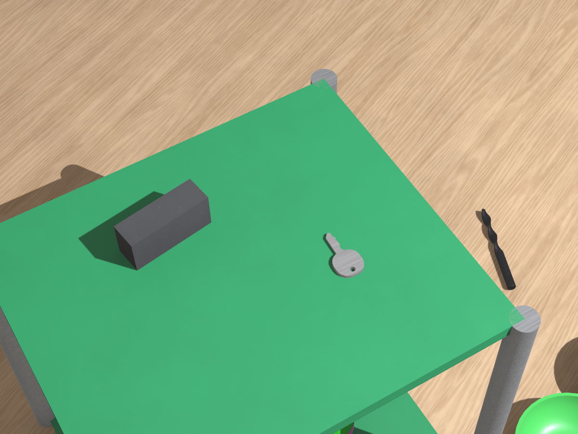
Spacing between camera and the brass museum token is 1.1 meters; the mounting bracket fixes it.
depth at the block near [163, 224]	0.745 meters.
